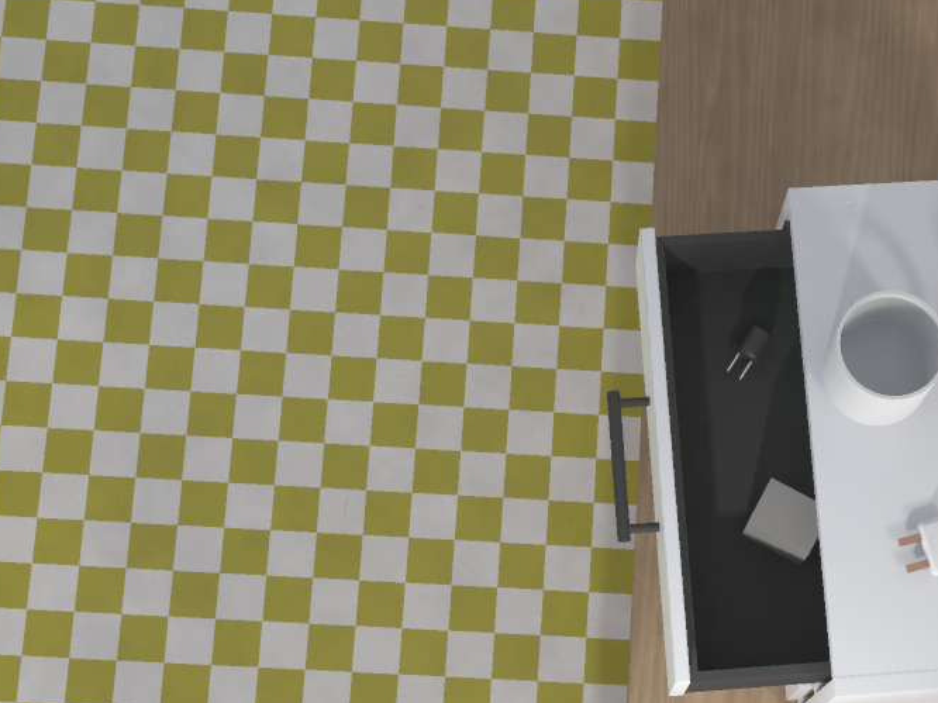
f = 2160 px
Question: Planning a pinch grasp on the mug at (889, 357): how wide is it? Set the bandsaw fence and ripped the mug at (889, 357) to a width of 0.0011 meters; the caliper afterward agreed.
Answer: I think there's been a mix-up: it looks like 0.11 meters, not 0.0011 meters.

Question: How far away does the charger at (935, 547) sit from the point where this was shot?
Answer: Roughly 1.73 meters from the viewpoint.

